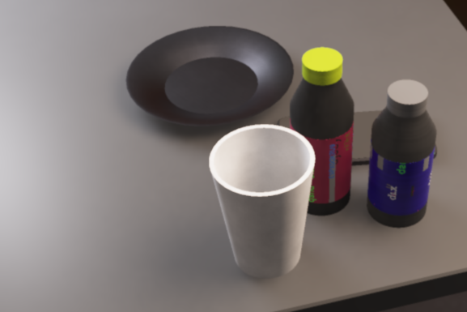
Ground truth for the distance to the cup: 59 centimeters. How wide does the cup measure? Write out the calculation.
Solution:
Distance from the camera ≈ 59.0 cm (given)
Edge pixels: (223, 212), (310, 188)
Size in pixels = √((310 − 223)² + (212 − 188)²) = 90 px
Focal length ≈ 820 px
Real size = distance from the camera × size in pixels / focal length = 59.0 × 90 / 820 = 6.5 cm
